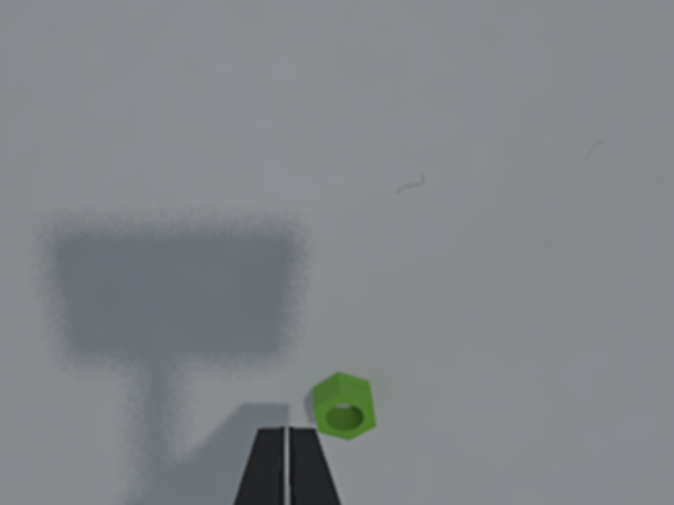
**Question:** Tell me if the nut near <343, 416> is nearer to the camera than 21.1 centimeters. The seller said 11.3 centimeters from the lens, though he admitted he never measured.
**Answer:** Yes.

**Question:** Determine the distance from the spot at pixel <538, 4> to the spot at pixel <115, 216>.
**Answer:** 11.1 centimeters.

